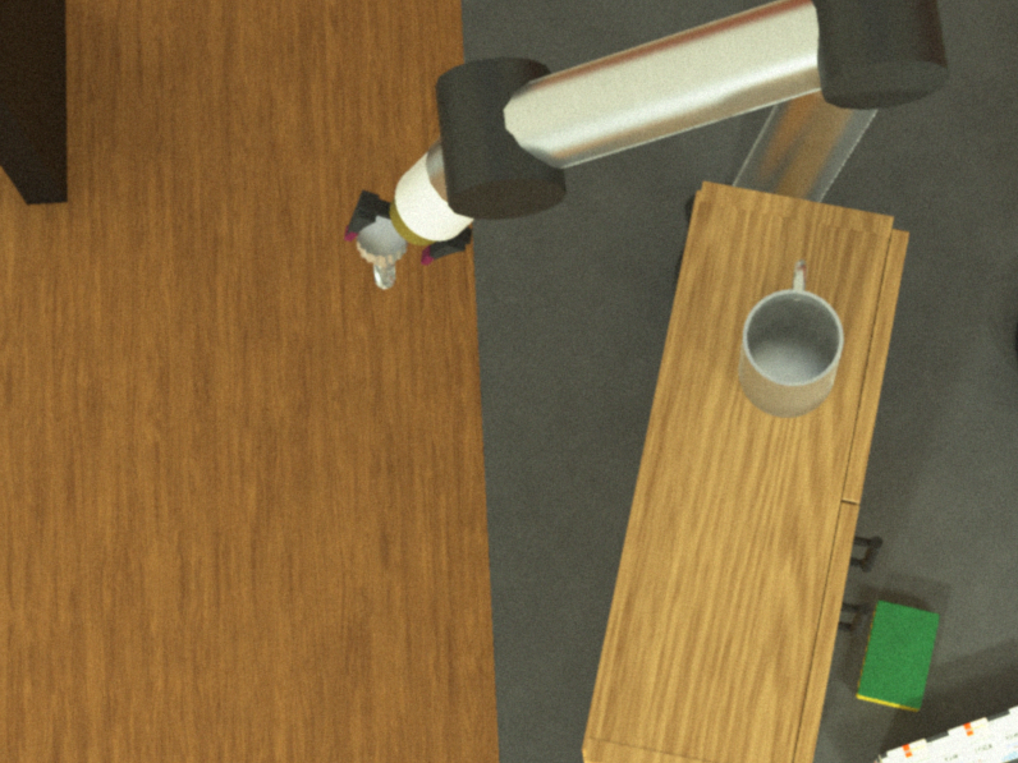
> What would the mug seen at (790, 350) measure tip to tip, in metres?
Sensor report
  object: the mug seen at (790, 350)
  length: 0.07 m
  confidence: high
0.07 m
